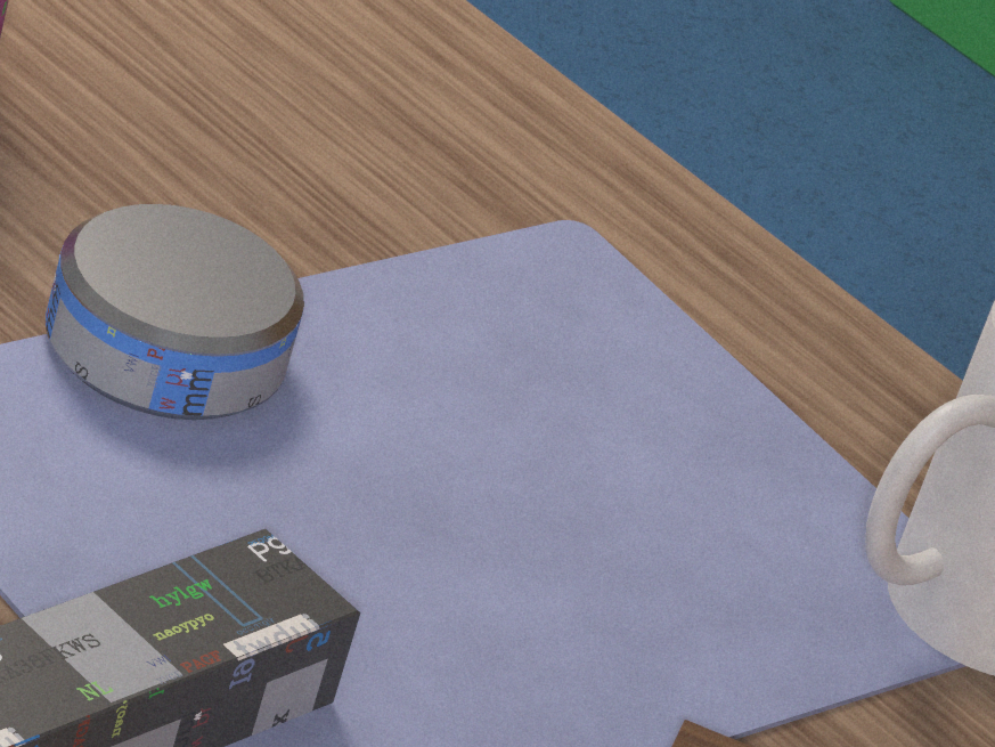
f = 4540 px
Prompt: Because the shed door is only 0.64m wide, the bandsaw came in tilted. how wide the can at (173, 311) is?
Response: about 0.08m

